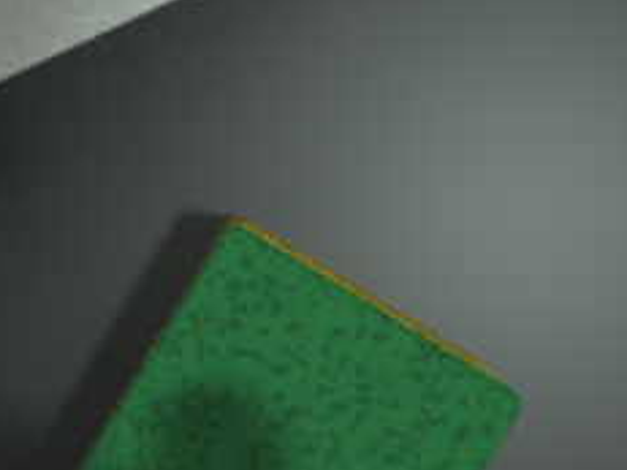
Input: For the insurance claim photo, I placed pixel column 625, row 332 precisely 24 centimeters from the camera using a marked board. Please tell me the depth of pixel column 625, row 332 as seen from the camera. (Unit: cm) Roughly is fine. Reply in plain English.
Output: The range from the camera to pixel column 625, row 332 is 24 centimeters.
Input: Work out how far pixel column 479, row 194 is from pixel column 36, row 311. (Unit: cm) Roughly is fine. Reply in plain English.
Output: Measured point to point, pixel column 479, row 194 and pixel column 36, row 311 are 10 centimeters apart.
